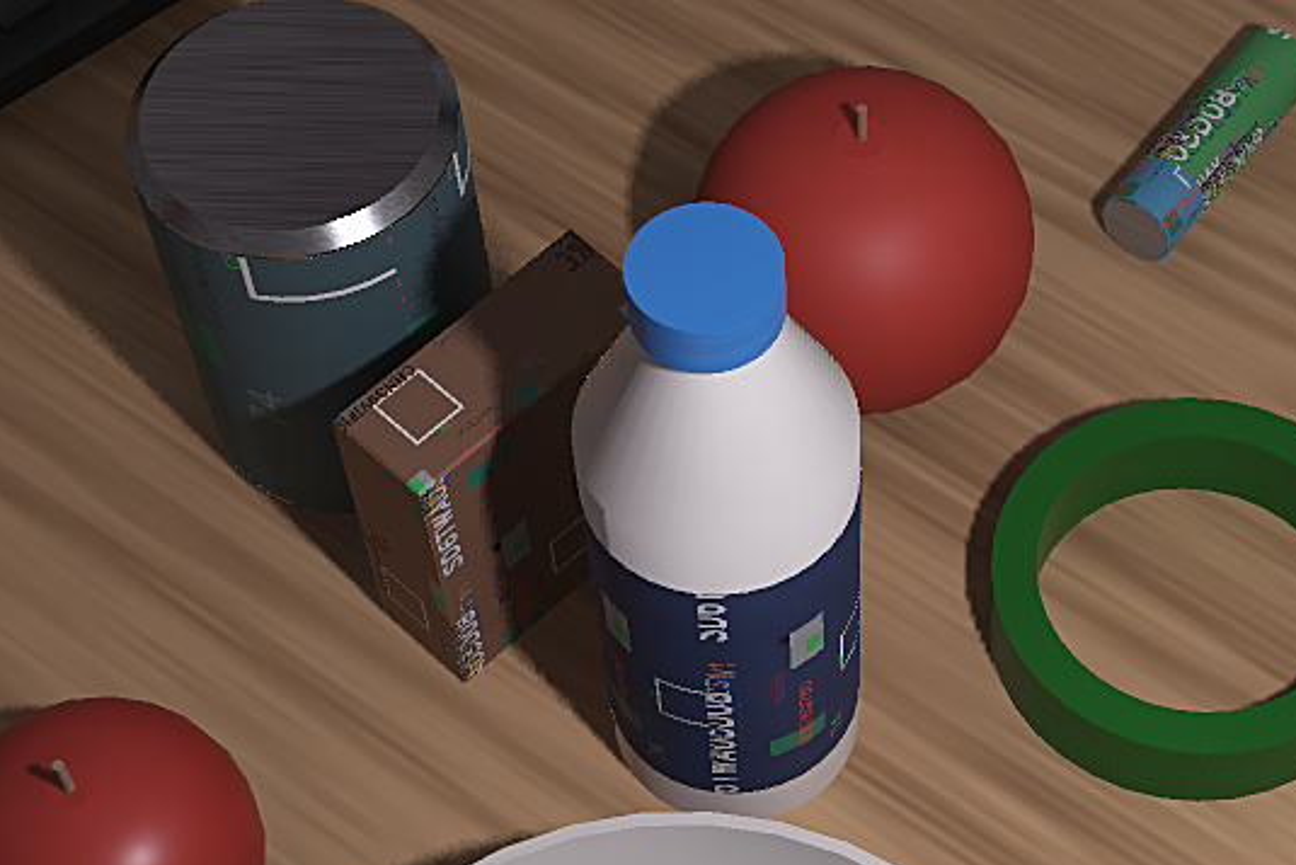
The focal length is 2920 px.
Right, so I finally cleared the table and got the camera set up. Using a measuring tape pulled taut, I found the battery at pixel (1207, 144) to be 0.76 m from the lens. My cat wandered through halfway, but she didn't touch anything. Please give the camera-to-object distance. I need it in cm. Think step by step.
Distance = 76.0 cm (given)
No estimate is needed, so the answer is 76.0 cm.
